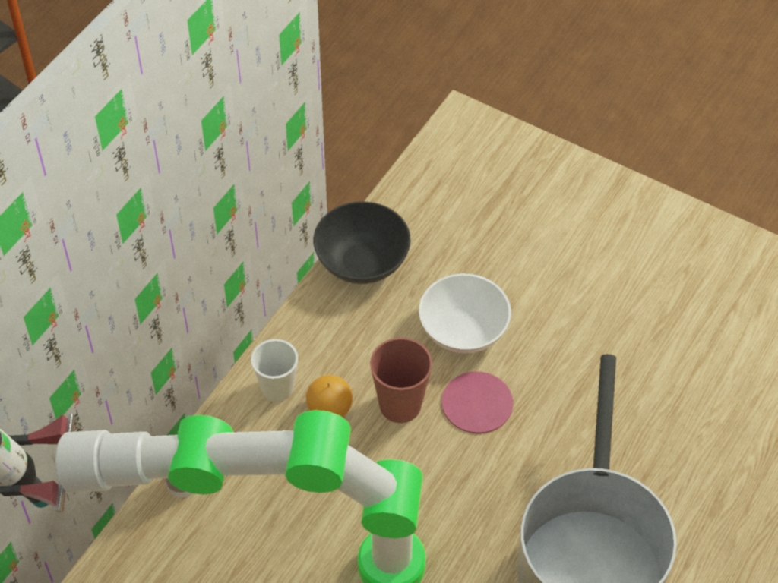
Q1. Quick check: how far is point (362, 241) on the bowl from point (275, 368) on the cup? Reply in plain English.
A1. It comes to 0.27 meters.

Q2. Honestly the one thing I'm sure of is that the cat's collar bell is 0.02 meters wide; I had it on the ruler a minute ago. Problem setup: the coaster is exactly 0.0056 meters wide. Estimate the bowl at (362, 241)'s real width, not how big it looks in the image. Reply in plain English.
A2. 0.15 meters, roughly.

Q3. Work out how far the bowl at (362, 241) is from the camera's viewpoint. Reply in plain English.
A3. Roughly 2.49 meters from the viewpoint.

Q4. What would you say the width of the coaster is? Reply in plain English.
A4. About 0.1 meters, going by the photo. Is 0.0056 meters a typo?

